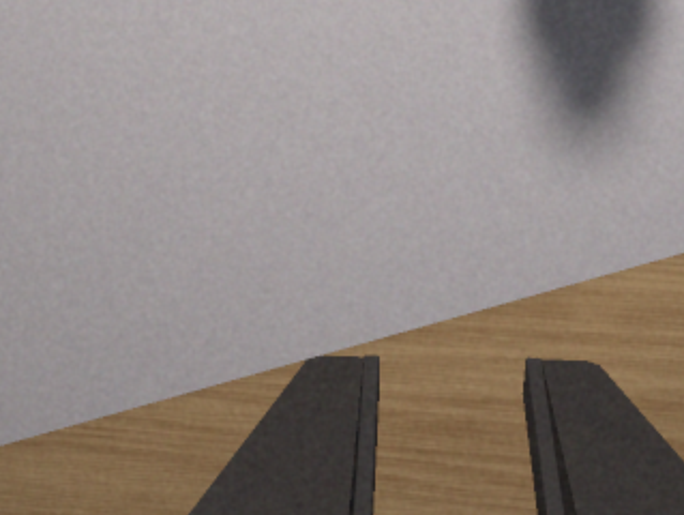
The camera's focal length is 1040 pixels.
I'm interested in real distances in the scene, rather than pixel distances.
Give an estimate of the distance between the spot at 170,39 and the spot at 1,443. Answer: ~233 millimeters
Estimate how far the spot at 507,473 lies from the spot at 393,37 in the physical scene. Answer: ~219 millimeters
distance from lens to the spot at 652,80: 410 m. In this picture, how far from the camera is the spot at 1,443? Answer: ~538 millimeters
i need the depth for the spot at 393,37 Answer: ~419 millimeters
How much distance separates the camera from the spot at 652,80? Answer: That 410 m doesn't fit this picture. I'd estimate 410 millimeters.
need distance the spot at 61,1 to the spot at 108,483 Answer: ~245 millimeters
